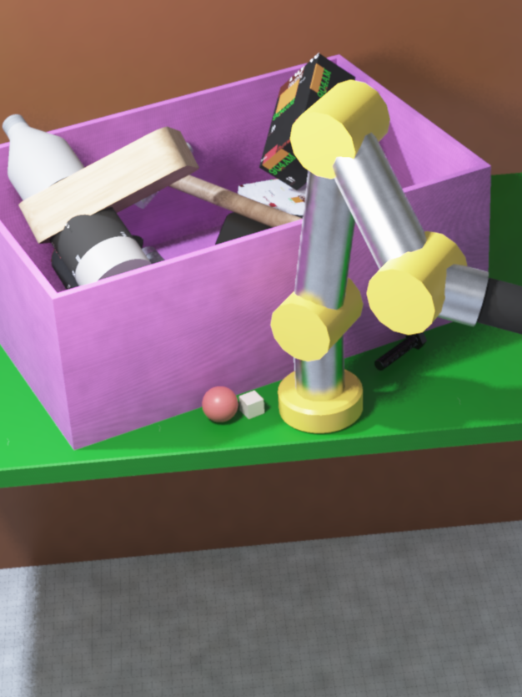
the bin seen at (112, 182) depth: 2.07 m
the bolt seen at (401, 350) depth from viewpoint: 2.2 m
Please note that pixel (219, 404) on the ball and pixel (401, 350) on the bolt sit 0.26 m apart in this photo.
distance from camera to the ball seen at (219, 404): 2.06 m
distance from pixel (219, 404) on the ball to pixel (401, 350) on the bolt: 0.26 m
